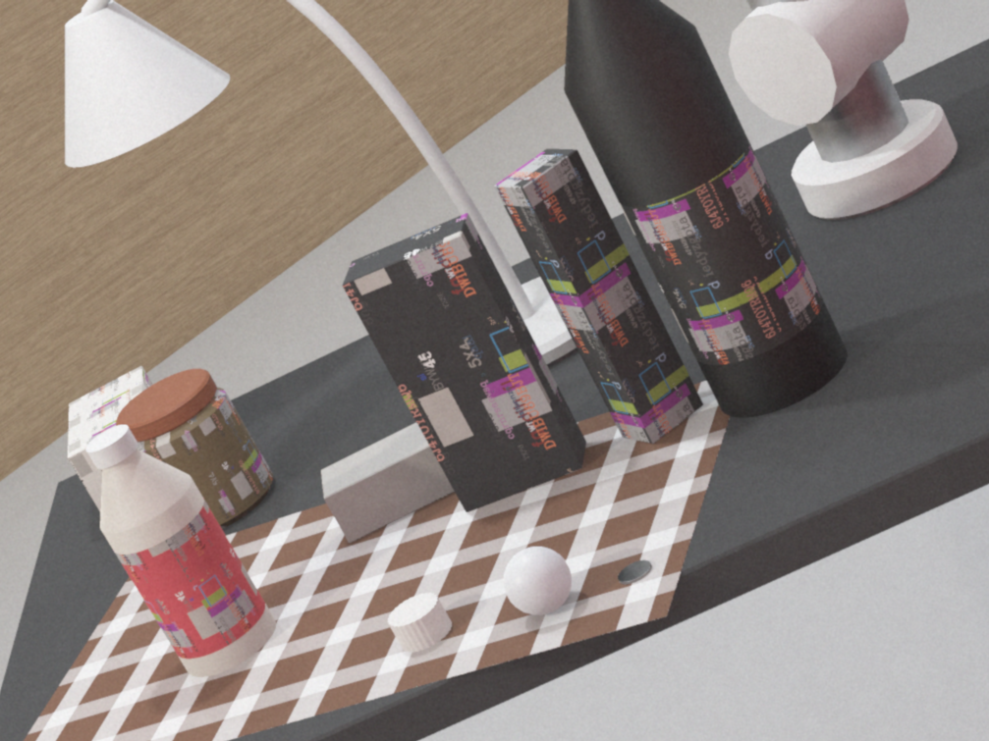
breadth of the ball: 4 centimeters
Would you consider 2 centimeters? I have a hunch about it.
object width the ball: 4 centimeters
